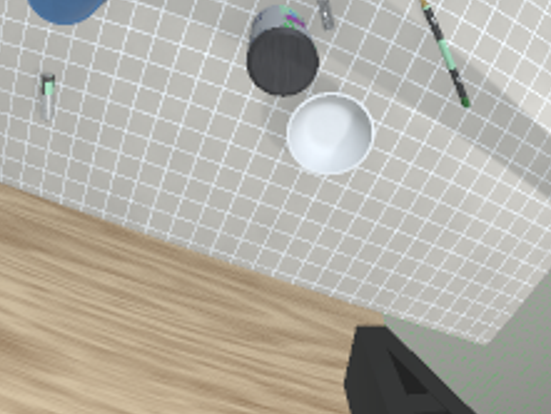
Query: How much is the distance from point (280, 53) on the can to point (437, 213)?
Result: around 12.4 inches
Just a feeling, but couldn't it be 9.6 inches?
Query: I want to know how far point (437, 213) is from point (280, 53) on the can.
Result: around 12.4 inches
